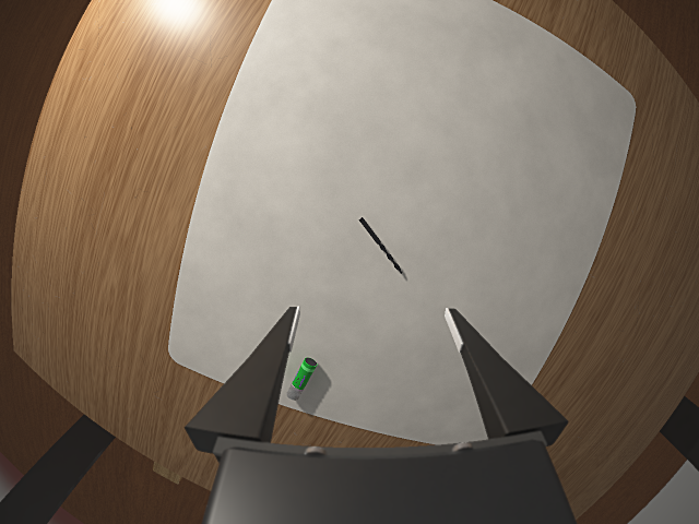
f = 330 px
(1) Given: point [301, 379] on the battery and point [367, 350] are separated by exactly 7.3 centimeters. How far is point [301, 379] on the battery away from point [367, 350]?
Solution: 7.3 centimeters
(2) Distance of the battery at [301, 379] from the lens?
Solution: 31.7 centimeters
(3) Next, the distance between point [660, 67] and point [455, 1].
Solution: 30.8 centimeters
